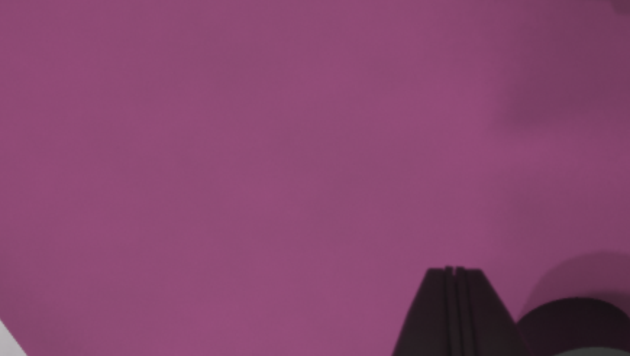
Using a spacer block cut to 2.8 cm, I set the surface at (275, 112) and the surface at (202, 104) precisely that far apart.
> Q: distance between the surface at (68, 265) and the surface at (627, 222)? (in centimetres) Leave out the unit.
24.2
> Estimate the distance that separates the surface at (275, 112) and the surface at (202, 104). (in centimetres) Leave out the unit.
2.8
